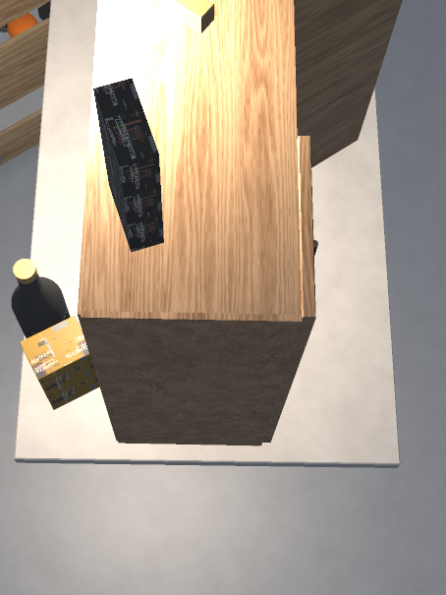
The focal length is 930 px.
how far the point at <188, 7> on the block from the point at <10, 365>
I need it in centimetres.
153.6 centimetres
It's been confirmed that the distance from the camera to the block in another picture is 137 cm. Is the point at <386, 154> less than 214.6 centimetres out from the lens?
no
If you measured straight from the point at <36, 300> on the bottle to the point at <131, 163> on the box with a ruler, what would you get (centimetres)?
53.6 centimetres
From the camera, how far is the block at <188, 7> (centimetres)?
105.8 centimetres
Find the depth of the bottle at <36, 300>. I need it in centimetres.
130 centimetres
